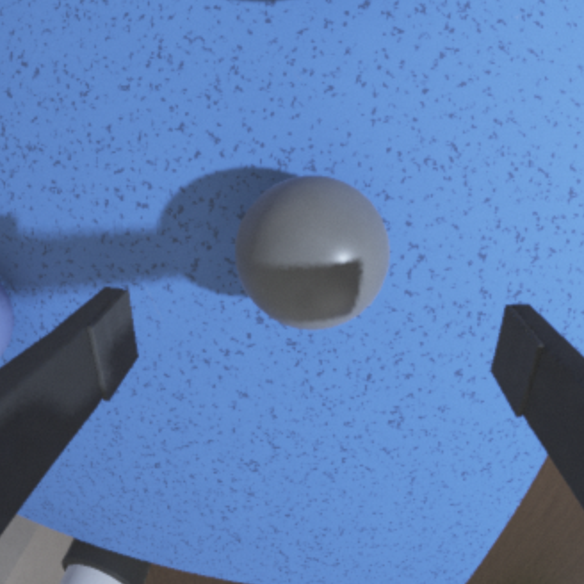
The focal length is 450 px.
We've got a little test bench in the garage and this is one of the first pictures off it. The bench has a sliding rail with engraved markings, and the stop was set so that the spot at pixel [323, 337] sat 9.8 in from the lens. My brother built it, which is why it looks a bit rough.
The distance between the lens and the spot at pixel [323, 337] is 9.8 in.
